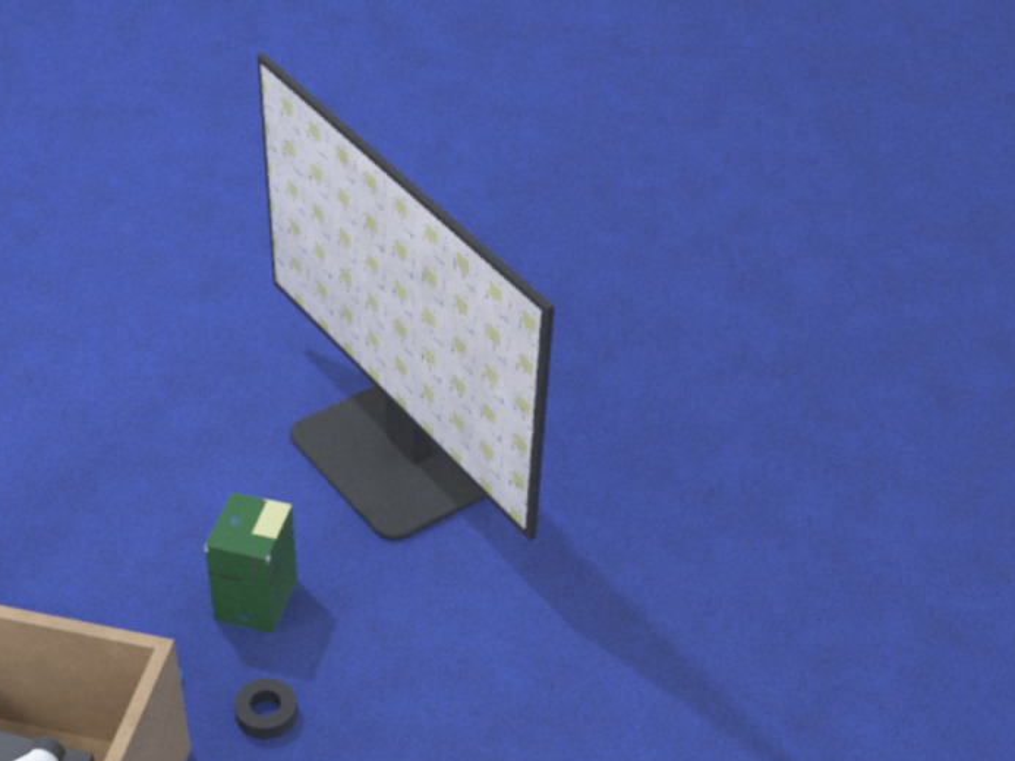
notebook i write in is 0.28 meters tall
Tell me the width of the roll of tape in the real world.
0.06 meters.
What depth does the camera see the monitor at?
1.85 meters.
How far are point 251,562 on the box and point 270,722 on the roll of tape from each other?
0.16 meters.
